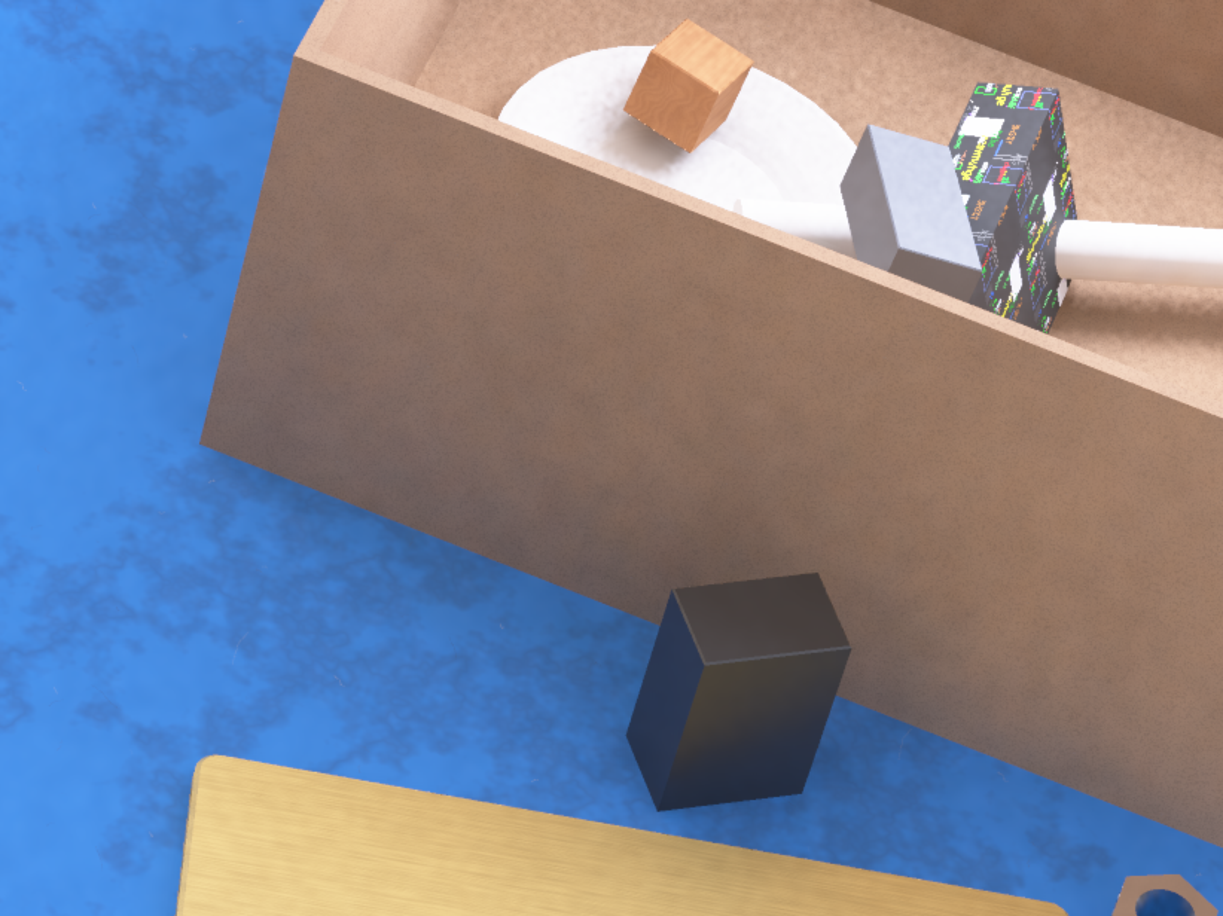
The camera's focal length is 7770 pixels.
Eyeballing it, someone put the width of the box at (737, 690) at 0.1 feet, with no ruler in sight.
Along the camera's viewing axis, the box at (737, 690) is 9.8 feet out.
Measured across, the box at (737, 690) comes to 0.3 feet.
